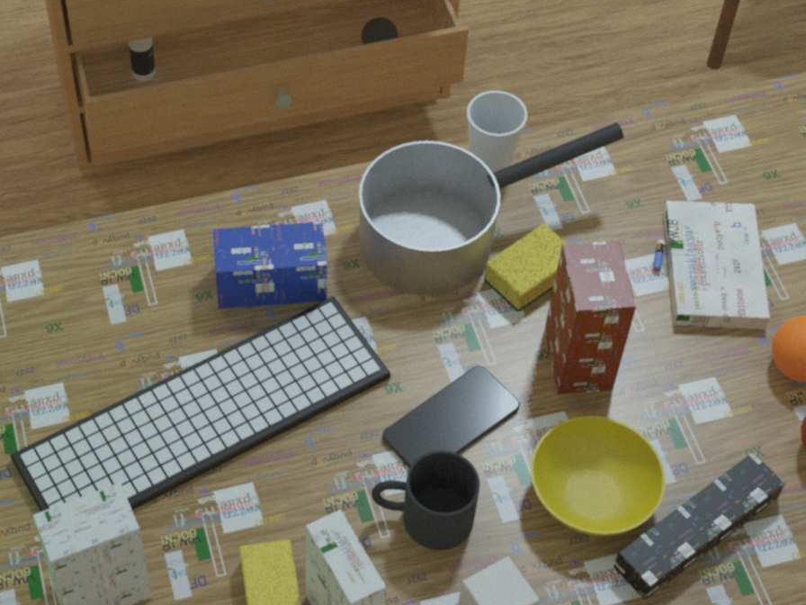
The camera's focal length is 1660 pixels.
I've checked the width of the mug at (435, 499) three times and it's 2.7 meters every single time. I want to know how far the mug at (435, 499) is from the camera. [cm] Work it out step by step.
2.7 meters can't be right, so I'll go by the picture.
Actual size ≈ 10.2 cm
Edge pixels: (405, 528), (470, 461)
Size in pixels = √((470 - 405)² + (528 - 461)²) = 93 px
Depth = focal length × actual size / size in pixels = 1660 × 10.2 / 93 = 182.1 cm
